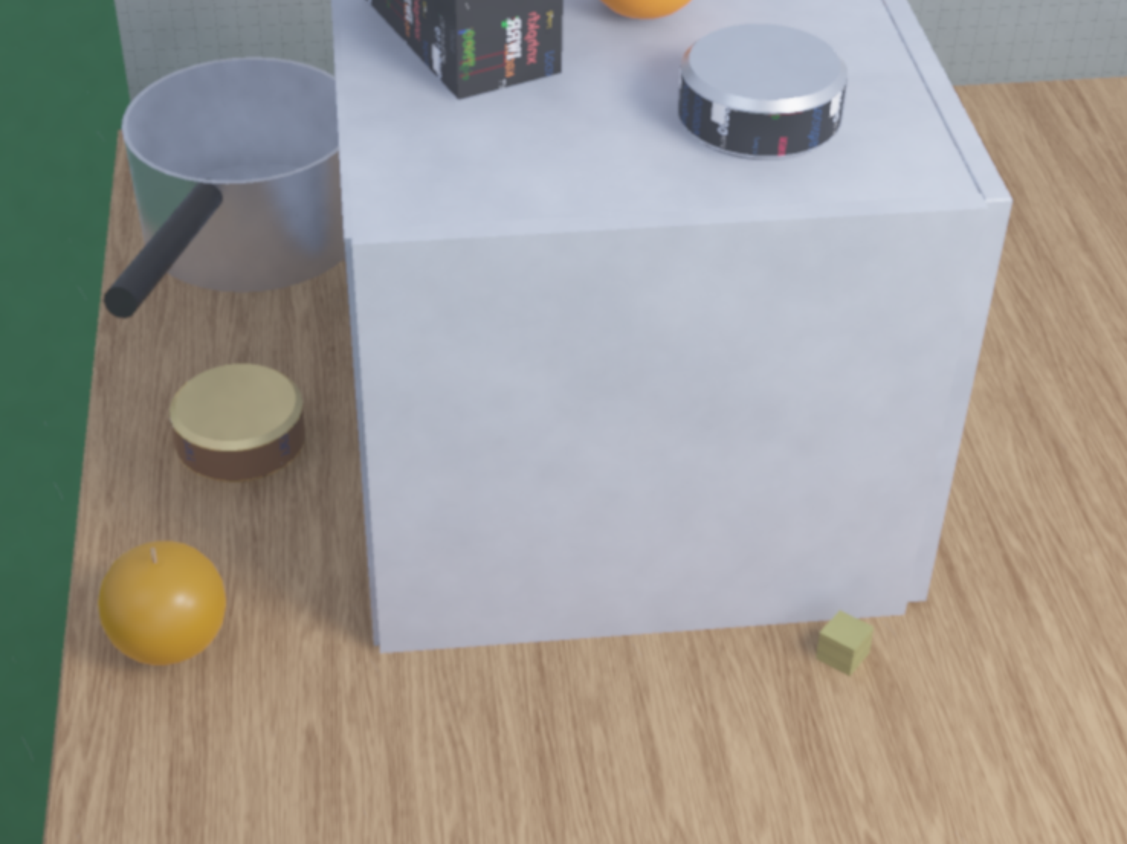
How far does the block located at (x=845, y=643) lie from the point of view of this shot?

1057 millimetres

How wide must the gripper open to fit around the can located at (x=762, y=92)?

82 millimetres

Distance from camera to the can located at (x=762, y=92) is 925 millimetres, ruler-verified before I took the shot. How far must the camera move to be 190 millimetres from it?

735 millimetres

